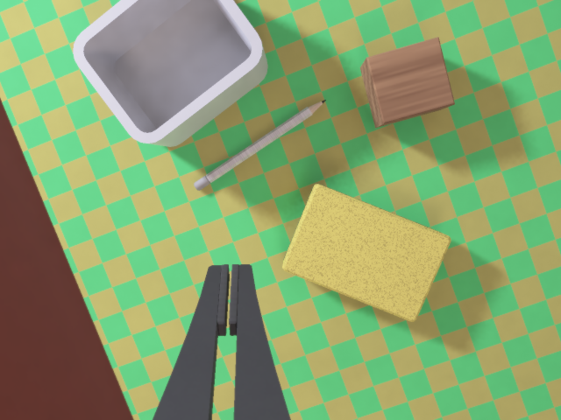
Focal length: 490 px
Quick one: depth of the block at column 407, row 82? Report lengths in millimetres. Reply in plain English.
It's roughly 361 millimetres from the lens.

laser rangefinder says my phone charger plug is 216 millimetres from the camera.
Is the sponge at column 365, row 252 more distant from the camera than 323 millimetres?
yes

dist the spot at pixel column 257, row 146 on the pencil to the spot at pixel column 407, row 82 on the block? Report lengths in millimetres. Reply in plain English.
Around 126 millimetres.

